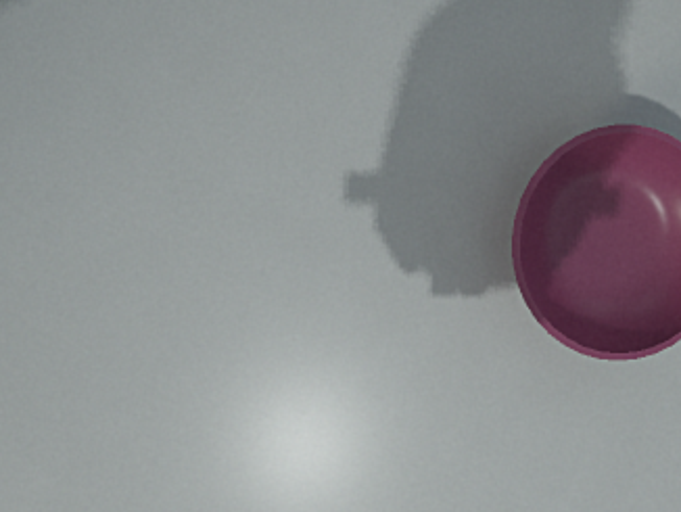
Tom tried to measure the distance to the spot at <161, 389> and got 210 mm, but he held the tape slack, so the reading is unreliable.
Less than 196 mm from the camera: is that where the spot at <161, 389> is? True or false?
False.
